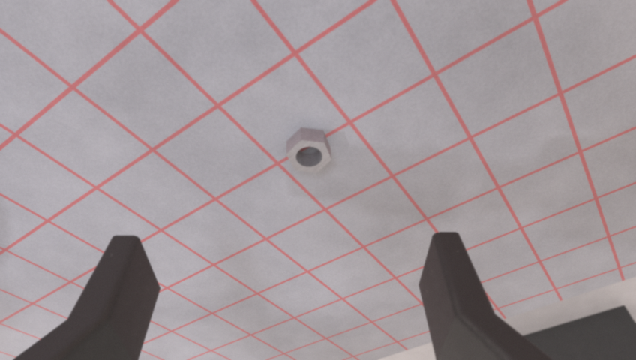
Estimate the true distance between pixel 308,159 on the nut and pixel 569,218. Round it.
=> Around 0.11 metres.
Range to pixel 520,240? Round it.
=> Around 0.18 metres.
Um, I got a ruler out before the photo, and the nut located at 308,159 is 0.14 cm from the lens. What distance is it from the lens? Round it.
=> I think there's been a mix-up: it looks like 0.14 metres, not 0.14 cm.
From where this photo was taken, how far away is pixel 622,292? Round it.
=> Around 1.9 metres.
